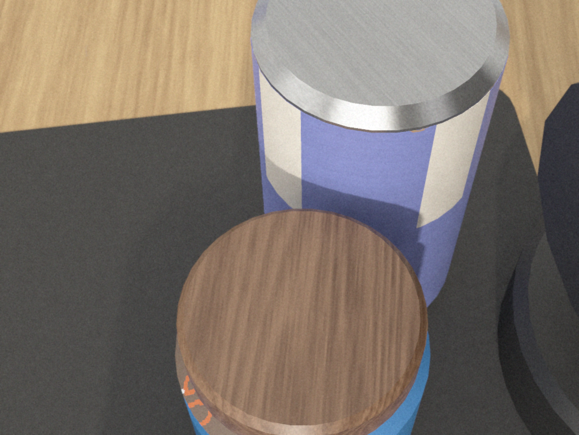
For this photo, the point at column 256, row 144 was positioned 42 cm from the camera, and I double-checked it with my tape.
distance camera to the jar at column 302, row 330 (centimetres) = 24.6
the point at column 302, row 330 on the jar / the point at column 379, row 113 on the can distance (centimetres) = 6.4
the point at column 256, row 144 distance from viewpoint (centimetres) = 42
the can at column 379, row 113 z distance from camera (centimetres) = 24.7
